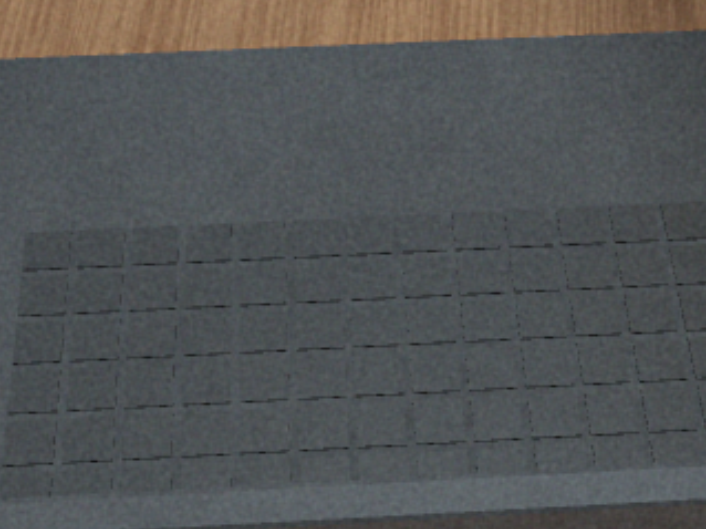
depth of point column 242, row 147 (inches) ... 21.7
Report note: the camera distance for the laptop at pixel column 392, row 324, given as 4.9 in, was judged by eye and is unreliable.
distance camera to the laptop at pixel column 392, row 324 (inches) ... 19.9
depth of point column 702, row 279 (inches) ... 20.2
